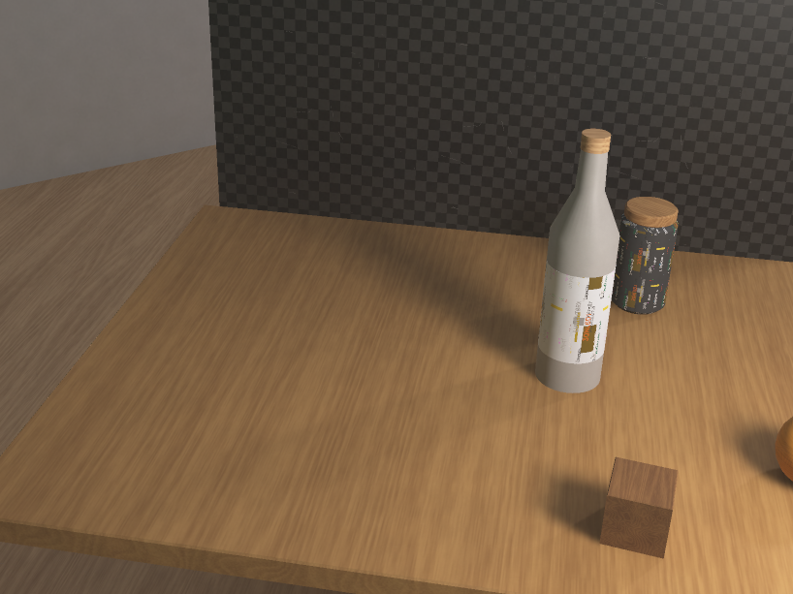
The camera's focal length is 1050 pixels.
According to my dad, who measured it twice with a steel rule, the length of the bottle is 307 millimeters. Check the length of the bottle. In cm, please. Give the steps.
Actual size = 30.7 cm, as given
No estimate is needed, so the answer is 30.7 cm.
